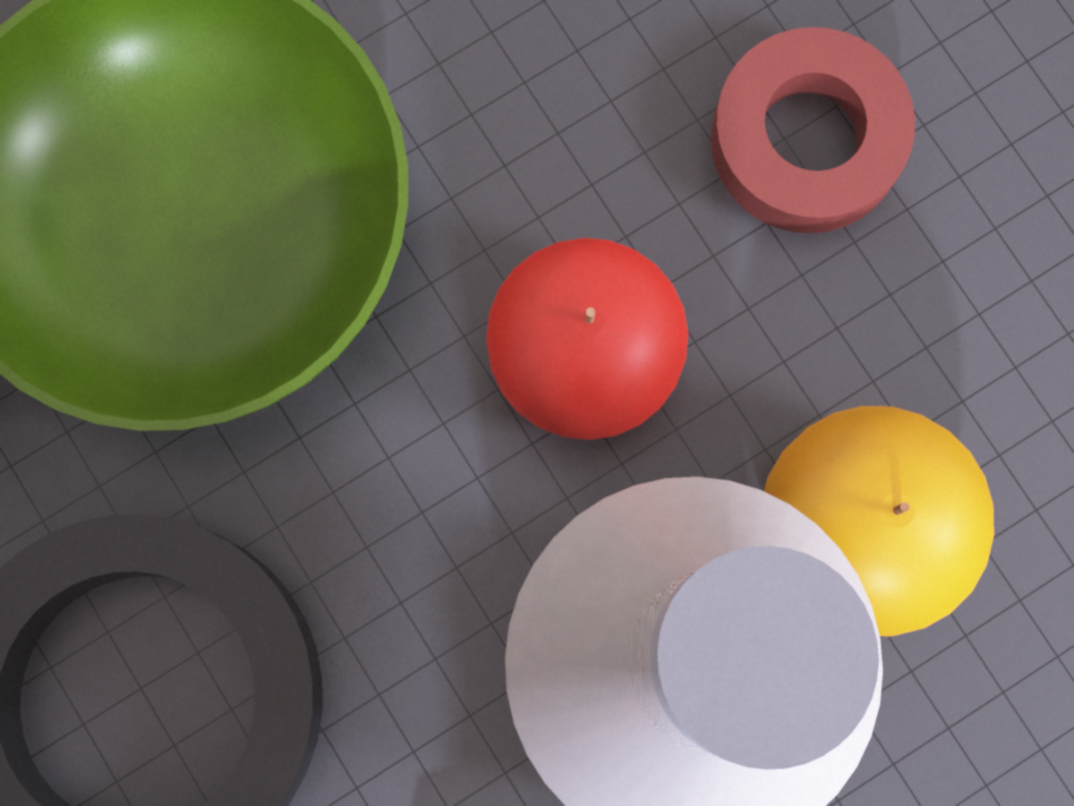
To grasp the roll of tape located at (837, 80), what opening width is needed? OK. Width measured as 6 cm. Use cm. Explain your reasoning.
Physical span = 6.0 cm (as stated)
Answer: 6.0 cm
